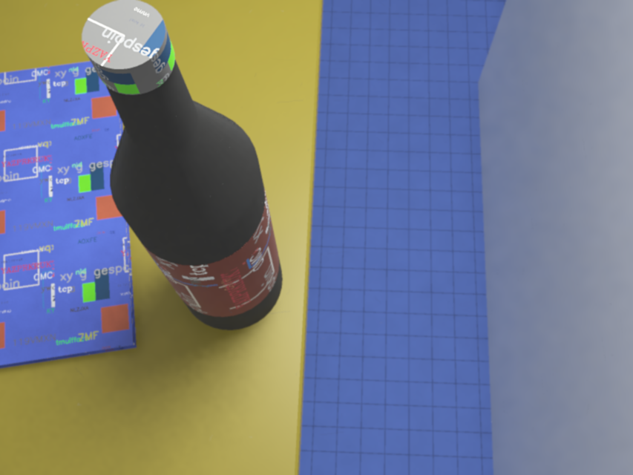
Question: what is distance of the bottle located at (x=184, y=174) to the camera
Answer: 12.9 inches

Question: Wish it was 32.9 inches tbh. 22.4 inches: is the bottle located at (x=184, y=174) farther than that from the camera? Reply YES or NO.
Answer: NO

